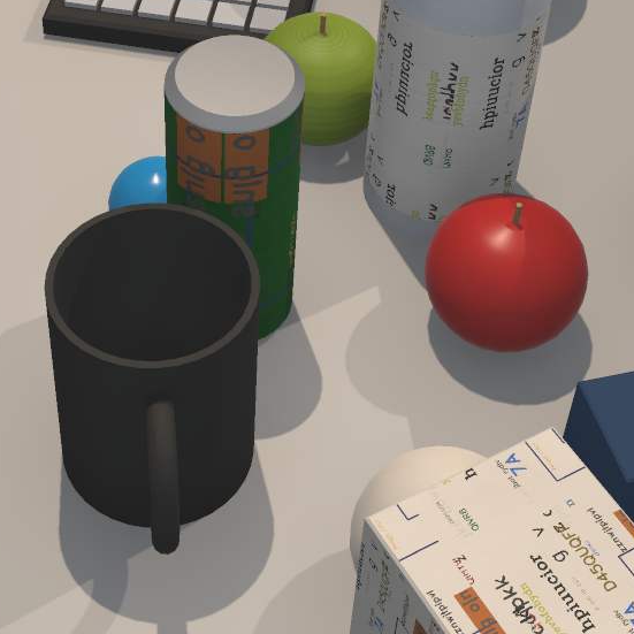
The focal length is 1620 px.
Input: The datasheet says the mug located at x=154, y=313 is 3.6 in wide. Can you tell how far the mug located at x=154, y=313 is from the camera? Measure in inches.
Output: 31.8
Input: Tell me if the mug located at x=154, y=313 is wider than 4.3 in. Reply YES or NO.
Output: NO
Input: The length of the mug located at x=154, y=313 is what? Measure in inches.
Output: 6
